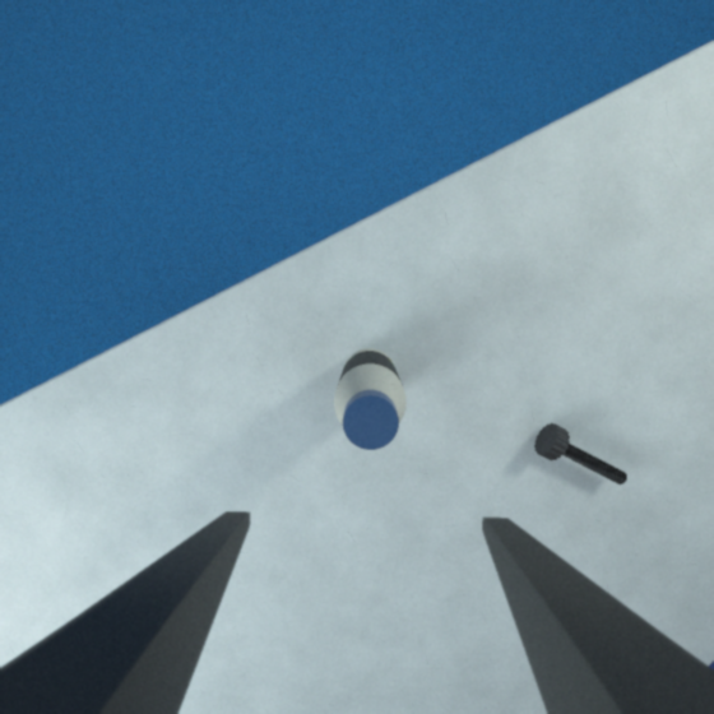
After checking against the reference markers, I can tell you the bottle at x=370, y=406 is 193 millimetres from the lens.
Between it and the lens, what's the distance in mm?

It's 193 millimetres away.

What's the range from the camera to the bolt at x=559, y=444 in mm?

That's 288 millimetres.

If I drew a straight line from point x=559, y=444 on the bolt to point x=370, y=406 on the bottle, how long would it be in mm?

It comes to 172 millimetres.

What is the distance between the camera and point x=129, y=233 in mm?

It's 1134 millimetres away.

